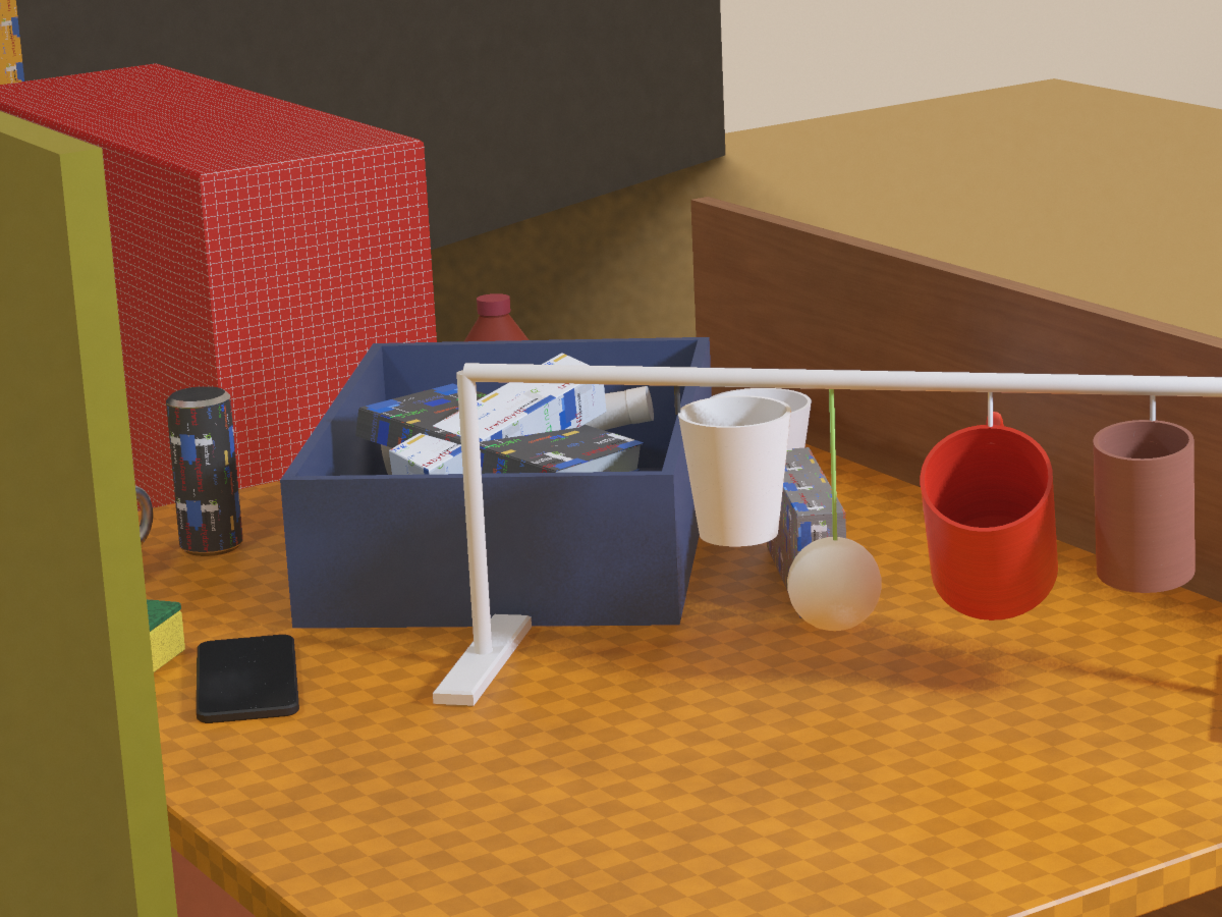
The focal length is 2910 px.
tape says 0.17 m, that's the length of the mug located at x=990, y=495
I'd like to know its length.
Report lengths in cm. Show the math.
True span = 17.0 cm, as given
There's nothing to calculate: the length is 17.0 cm.
